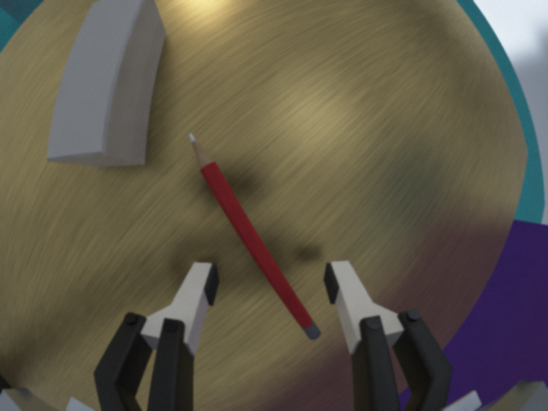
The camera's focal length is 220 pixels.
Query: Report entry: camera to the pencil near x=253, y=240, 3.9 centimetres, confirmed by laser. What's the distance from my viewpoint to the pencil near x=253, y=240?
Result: 3.9 centimetres
